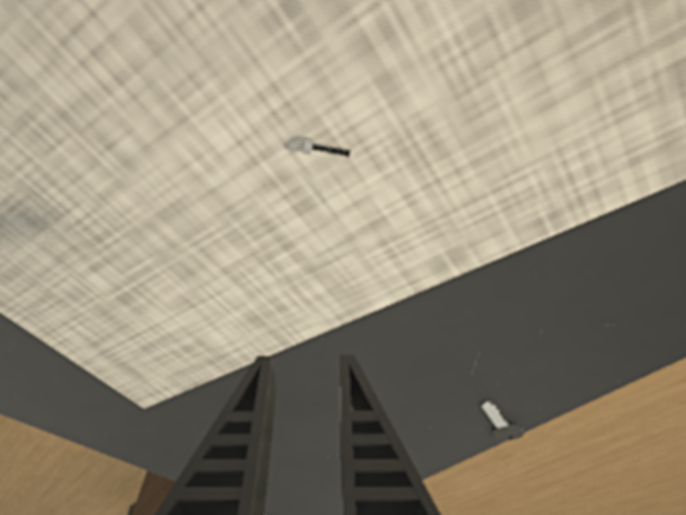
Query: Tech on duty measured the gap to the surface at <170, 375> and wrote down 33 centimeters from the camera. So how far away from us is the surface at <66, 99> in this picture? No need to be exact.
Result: It's 20 centimeters away.
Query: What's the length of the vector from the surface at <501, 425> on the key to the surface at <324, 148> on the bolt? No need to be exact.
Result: 26 centimeters
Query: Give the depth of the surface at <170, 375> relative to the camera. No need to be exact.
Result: The depth is 33 centimeters.
